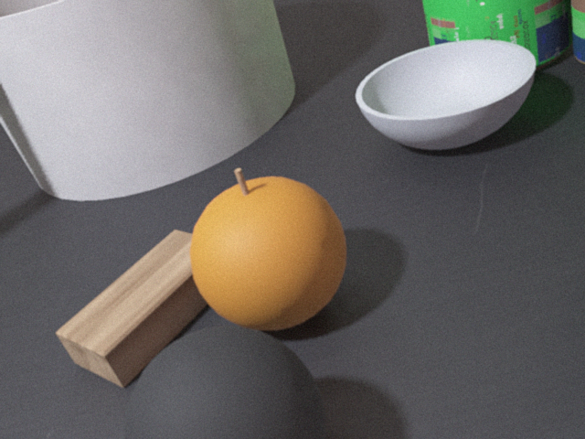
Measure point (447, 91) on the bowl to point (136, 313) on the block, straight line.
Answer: About 21.5 centimeters apart.
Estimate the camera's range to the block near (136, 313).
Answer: Approximately 25.8 centimeters.
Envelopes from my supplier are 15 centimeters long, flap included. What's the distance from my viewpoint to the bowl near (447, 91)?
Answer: The camera is 36.8 centimeters from the bowl near (447, 91).
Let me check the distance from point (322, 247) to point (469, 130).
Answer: They're about 11.5 centimeters apart.
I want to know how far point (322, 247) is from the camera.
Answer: Close to 23 centimeters.
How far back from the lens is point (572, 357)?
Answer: That's 20.8 centimeters.
